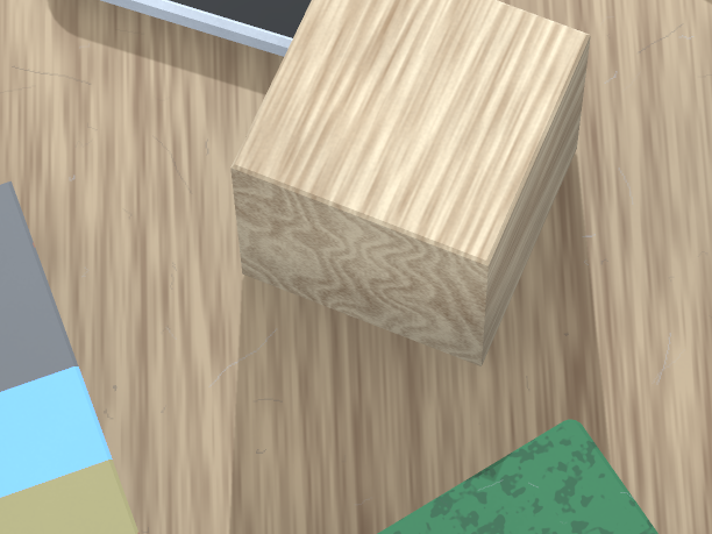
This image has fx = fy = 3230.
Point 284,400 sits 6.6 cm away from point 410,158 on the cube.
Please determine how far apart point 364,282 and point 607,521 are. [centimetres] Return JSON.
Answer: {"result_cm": 7.2}
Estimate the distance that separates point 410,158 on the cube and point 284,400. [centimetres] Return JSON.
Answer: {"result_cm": 6.6}
